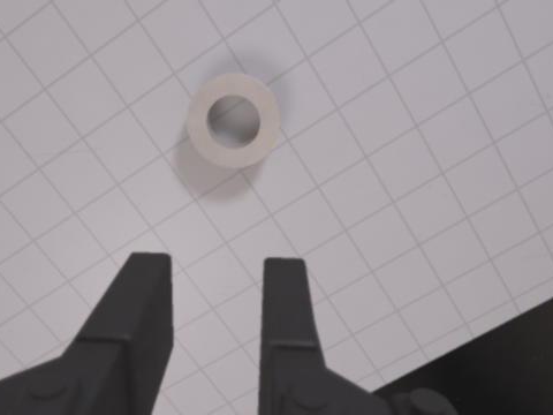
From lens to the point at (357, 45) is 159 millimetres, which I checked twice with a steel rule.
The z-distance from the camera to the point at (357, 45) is 159 millimetres.
